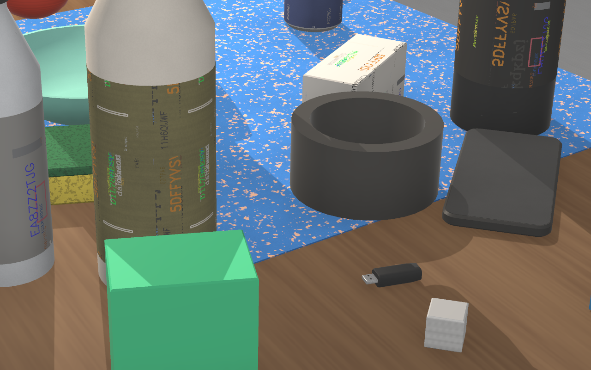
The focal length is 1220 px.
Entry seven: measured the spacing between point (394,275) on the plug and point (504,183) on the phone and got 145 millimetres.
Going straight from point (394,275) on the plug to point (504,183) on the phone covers 145 millimetres.
